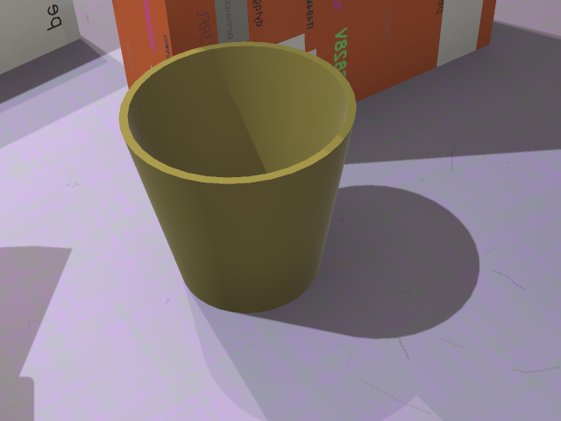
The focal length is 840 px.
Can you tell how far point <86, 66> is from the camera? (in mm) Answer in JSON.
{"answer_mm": 452}
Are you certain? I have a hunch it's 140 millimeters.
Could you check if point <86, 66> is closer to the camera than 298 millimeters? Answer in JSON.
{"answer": false}
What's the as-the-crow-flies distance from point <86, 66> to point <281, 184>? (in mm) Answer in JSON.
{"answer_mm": 223}
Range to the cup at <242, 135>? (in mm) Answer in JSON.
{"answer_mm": 340}
